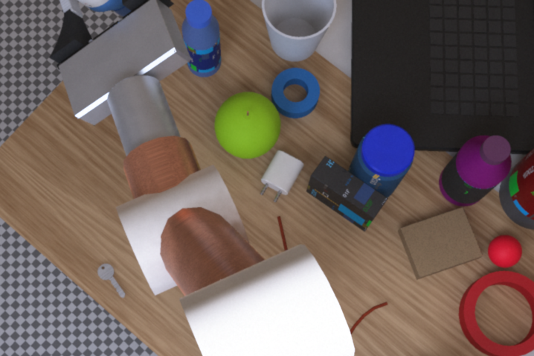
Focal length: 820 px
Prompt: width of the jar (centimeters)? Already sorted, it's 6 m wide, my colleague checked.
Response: That 6 m doesn't fit this picture. I'd estimate 6 centimeters.

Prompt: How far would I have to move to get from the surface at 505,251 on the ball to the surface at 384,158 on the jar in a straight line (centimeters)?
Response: 19.8 centimeters

